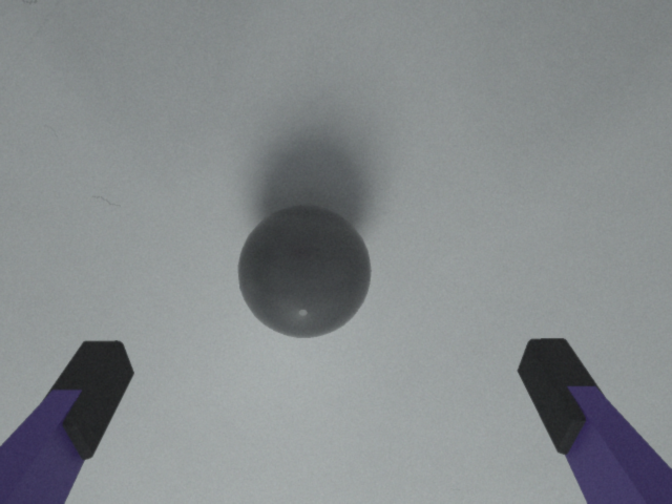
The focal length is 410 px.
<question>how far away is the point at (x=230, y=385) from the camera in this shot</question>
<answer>18.8 cm.</answer>
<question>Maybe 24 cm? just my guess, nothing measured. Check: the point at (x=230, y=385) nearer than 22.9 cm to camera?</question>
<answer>Yes.</answer>
